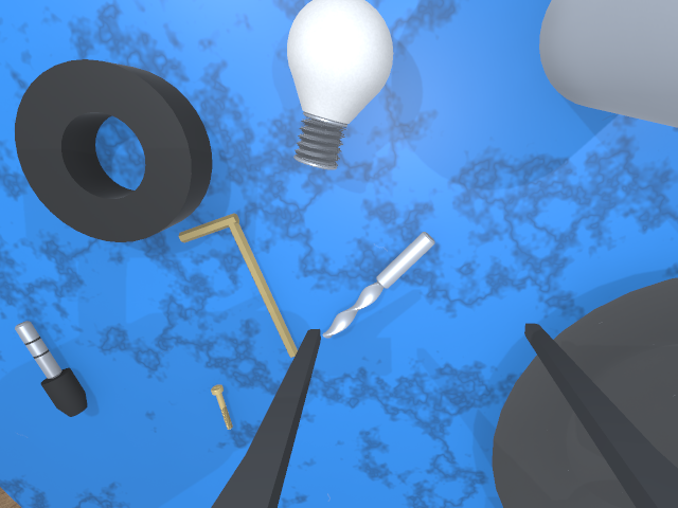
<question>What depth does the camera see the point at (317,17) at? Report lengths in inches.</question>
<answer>5 inches</answer>
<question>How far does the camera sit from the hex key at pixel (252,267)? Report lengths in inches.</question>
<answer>7.4 inches</answer>
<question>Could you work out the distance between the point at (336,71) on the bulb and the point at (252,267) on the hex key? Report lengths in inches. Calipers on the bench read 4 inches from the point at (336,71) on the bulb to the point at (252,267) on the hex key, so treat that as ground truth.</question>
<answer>4 inches</answer>
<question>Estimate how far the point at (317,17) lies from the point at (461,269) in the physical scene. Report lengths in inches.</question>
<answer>4.8 inches</answer>
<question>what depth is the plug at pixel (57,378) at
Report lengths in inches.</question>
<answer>9.2 inches</answer>
